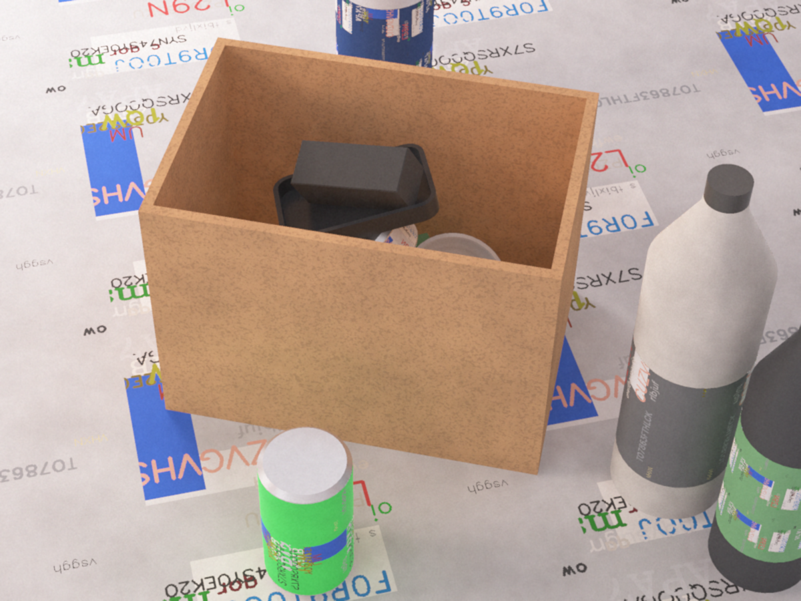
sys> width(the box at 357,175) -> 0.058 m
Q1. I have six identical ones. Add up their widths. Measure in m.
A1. 0.348 m

